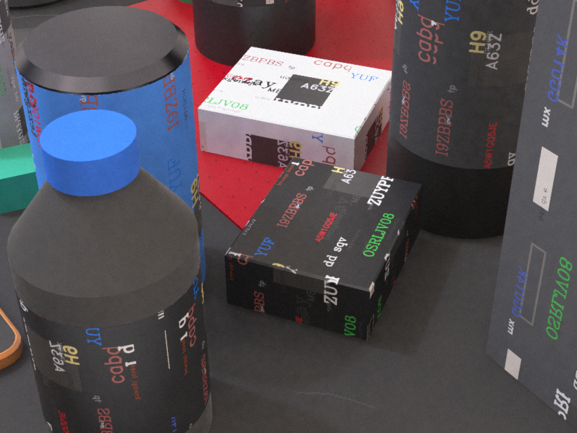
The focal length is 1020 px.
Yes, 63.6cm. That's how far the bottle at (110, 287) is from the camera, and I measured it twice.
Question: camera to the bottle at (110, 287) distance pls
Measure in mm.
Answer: 636

